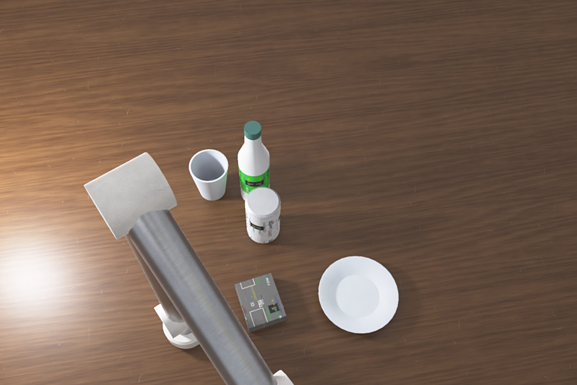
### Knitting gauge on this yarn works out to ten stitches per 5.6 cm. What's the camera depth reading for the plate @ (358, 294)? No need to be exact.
About 107 cm

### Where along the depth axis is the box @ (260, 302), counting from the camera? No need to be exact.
About 104 cm

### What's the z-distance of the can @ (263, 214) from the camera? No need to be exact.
About 102 cm

